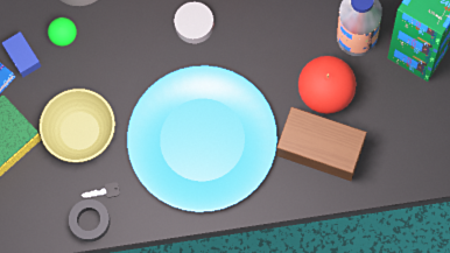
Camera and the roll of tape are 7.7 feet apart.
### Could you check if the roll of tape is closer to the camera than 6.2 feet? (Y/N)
N

